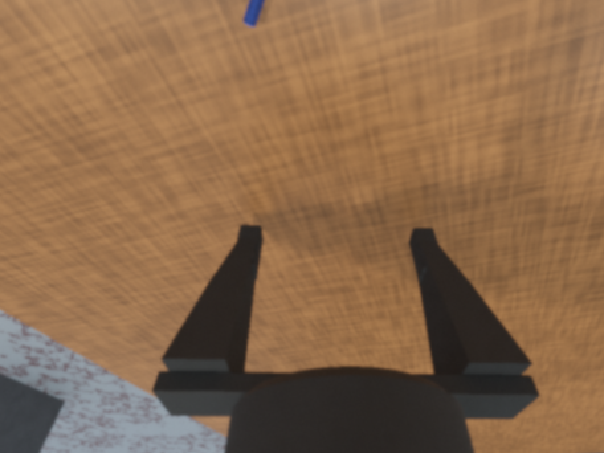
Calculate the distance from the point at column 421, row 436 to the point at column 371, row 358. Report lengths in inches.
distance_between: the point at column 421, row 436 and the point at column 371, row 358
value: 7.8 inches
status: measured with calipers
7.8

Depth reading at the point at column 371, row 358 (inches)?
10.4

